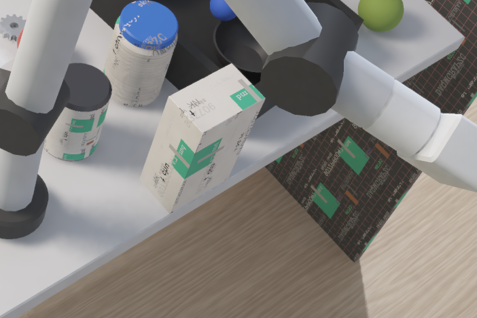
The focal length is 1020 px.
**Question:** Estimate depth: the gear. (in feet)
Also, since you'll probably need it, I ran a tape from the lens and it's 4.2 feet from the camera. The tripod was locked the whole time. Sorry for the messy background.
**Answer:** It's 4.2 feet away.

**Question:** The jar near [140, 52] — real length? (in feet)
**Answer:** 0.4 feet.

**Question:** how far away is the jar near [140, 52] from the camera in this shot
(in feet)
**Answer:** 3.9 feet.

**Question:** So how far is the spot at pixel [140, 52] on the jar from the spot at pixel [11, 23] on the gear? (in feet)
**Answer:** Straight line: 0.7 feet.

